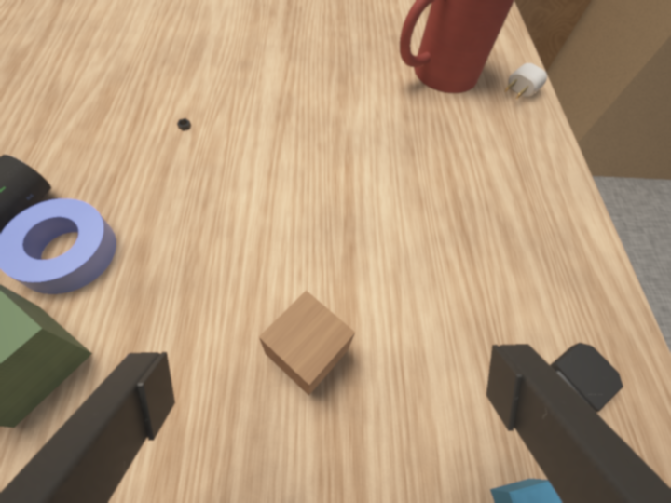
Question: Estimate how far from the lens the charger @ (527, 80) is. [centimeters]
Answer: 35.3 cm.

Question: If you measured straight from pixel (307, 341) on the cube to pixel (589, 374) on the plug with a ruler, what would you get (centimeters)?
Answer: 17.3 cm.

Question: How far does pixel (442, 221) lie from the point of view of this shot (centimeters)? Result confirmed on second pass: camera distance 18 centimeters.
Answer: 18 cm.

